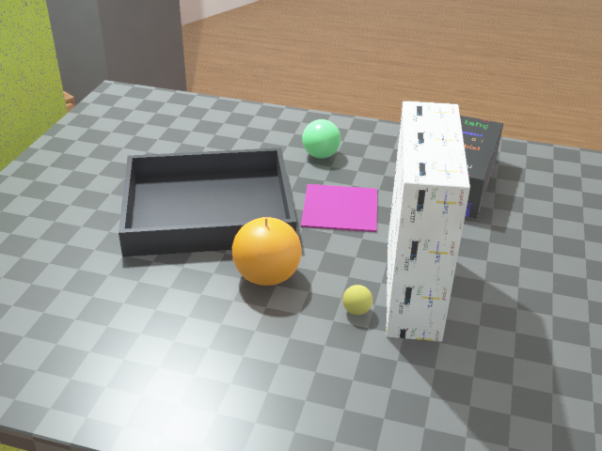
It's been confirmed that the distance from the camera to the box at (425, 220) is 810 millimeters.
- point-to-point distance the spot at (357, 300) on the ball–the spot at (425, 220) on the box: 167 millimeters
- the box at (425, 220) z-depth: 810 millimeters
